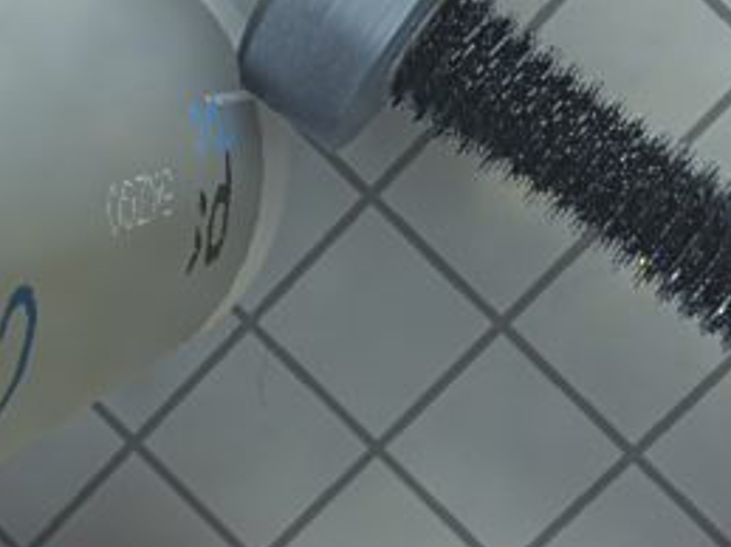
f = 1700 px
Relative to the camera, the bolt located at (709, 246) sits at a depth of 210 millimetres.
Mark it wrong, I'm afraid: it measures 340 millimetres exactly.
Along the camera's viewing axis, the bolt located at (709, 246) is 340 millimetres out.
